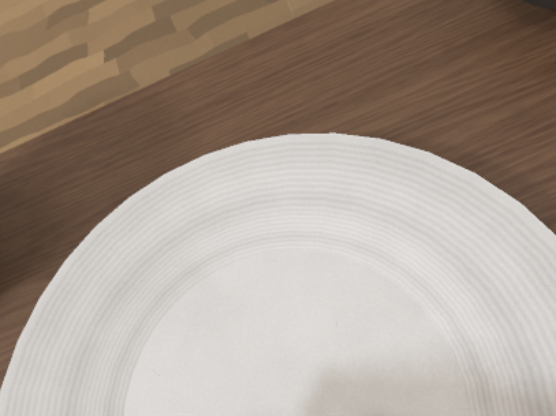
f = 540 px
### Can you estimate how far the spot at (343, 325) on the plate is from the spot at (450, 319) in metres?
Roughly 0.032 m in a straight line.

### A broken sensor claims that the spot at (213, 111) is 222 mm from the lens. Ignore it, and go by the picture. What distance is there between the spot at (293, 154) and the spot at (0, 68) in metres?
Approximately 0.19 m.

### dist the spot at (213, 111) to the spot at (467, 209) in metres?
About 0.117 m, straight-line.

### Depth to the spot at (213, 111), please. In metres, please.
0.237 m.

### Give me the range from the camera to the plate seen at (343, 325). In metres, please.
Depth: 0.174 m.

